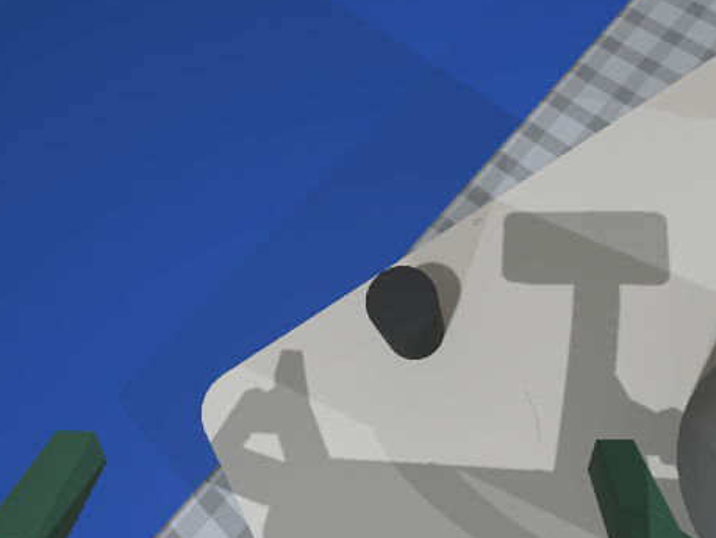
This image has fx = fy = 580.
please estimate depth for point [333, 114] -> It's roughly 1.196 m from the lens.
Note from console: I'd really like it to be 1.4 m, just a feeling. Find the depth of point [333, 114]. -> It's about 1.196 m away.
